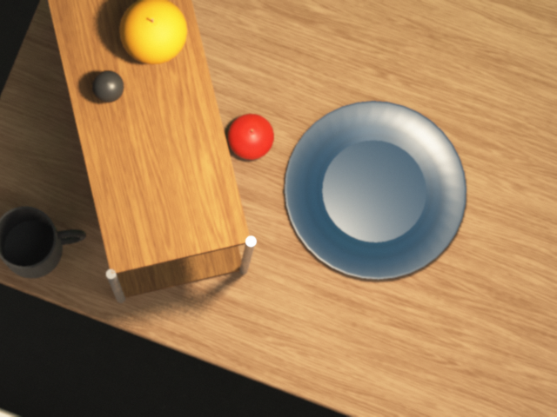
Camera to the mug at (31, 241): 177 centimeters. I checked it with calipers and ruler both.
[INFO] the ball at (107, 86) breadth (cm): 3
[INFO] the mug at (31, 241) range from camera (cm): 177
